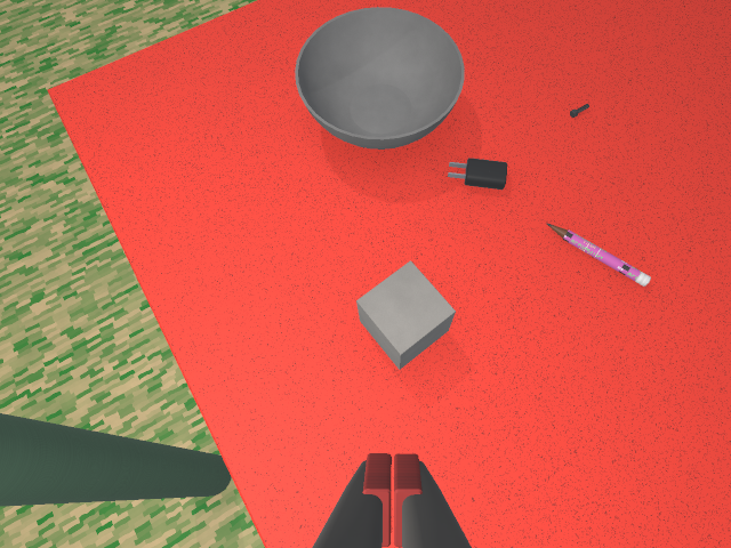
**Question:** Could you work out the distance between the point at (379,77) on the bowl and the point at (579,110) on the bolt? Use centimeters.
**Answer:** 22.2cm

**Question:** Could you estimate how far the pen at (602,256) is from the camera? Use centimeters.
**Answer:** 49cm

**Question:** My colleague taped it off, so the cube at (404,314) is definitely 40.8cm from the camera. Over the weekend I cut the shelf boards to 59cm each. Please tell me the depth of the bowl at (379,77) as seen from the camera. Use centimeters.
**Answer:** 56.1cm

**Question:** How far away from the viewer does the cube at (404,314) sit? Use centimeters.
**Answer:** 40.8cm

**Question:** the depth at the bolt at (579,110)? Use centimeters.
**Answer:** 53.5cm

